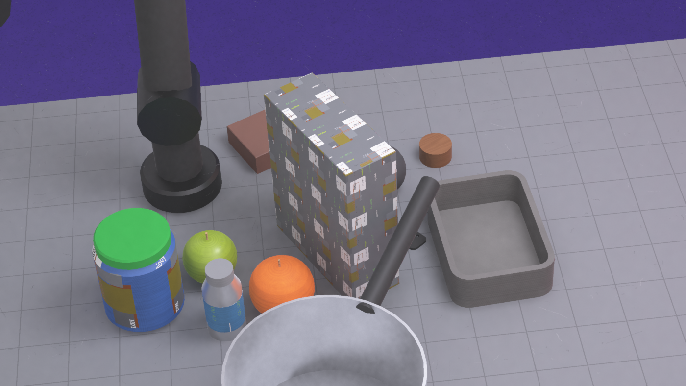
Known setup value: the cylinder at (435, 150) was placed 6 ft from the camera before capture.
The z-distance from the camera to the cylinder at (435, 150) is 6 ft.
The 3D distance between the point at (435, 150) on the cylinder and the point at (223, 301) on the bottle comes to 1 ft.
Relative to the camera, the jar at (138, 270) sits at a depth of 5 ft.
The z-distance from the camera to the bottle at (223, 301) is 5 ft.
